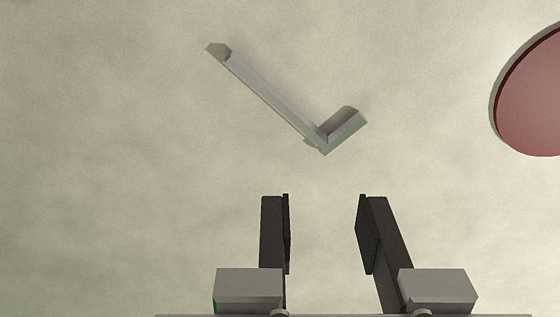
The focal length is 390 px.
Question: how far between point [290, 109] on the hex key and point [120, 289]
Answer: 0.218 m

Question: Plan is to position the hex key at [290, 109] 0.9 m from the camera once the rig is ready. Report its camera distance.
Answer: 0.229 m

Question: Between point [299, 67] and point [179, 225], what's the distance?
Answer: 0.147 m

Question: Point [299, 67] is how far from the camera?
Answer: 0.223 m

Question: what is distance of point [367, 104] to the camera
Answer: 0.238 m

